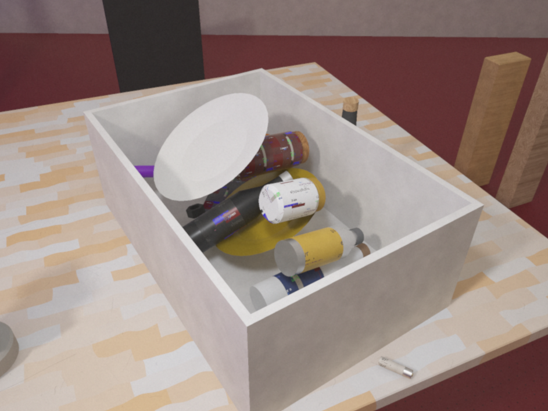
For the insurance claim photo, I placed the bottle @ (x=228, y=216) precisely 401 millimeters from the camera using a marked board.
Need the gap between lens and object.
401 millimeters
